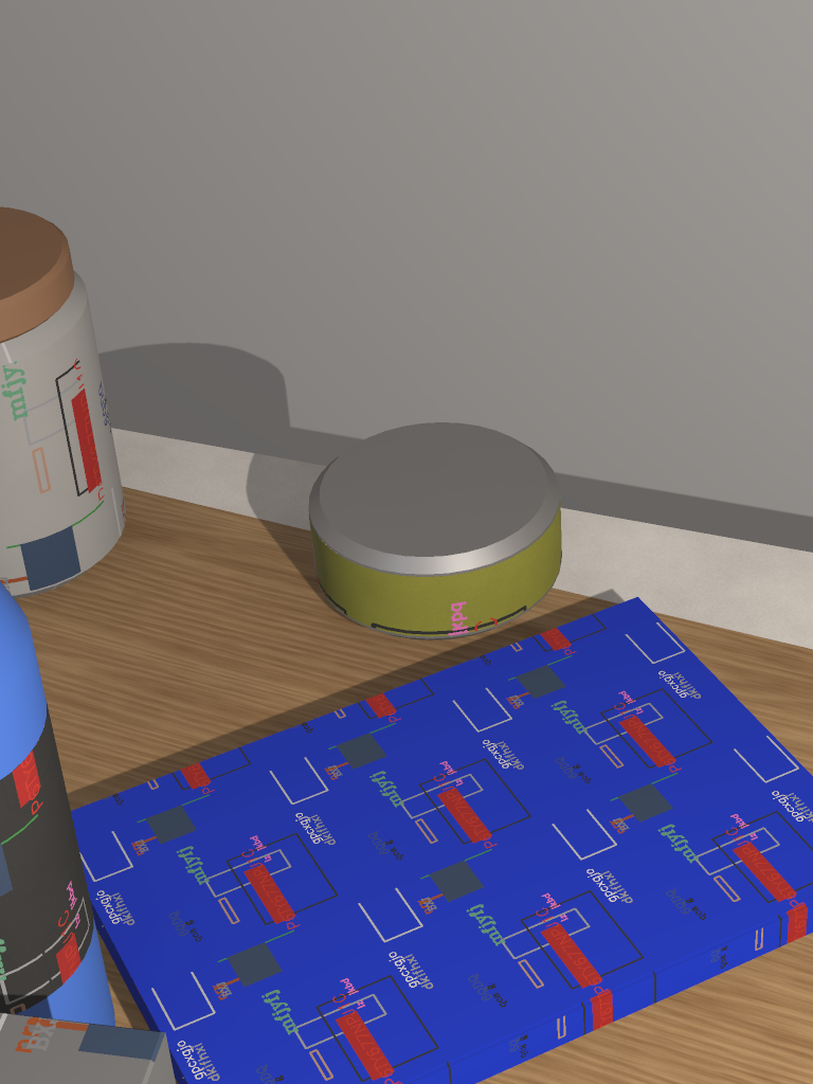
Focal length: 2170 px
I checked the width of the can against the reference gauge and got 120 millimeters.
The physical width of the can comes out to 120 millimeters.
